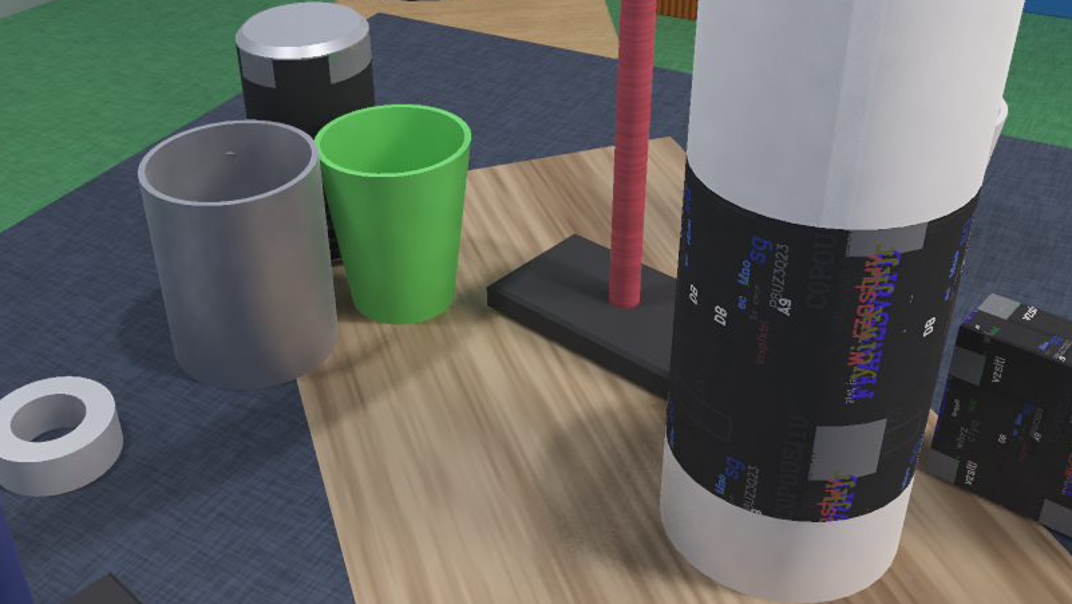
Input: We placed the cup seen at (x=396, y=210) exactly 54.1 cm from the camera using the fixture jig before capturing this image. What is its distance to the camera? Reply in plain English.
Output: I'll go with the given 54.1 cm.
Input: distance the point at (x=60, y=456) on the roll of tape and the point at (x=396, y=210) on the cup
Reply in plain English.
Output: Straight line: 17.8 cm.
